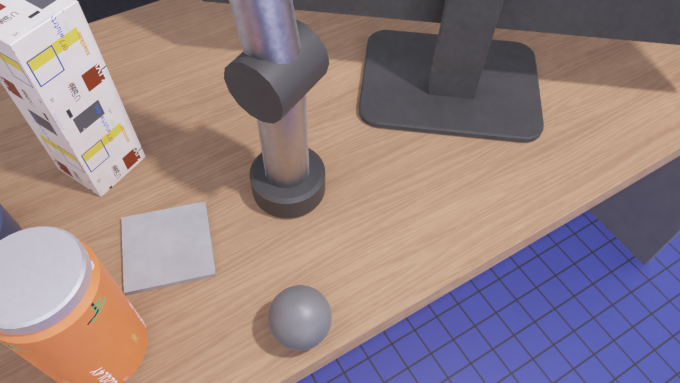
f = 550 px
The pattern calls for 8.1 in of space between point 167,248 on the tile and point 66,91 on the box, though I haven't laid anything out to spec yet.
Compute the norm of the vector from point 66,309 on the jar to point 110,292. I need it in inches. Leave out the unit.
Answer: 1.9
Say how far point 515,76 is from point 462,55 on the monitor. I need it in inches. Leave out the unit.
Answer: 4.4
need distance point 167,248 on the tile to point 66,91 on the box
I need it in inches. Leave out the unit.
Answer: 6.8
